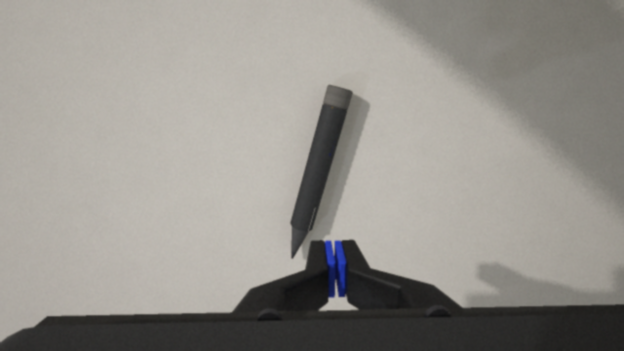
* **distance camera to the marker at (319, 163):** 20.4 centimetres
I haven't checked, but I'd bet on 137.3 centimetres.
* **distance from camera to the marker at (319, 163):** 20.4 centimetres
